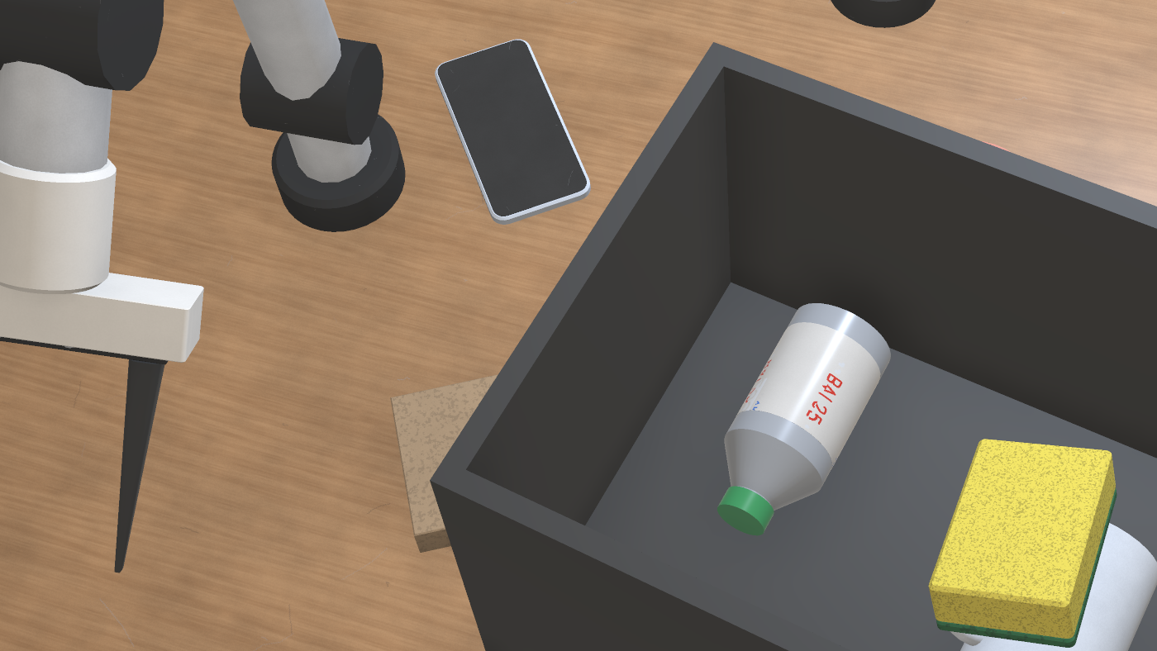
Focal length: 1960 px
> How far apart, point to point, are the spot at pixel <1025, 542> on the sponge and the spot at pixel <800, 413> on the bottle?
roughly 17.3 centimeters
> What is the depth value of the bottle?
I'd estimate 112.2 centimeters.
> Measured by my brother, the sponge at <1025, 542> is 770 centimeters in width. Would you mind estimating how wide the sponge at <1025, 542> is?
It looks closer to 7.6 centimeters, so I'd double-check that 770 centimeters.
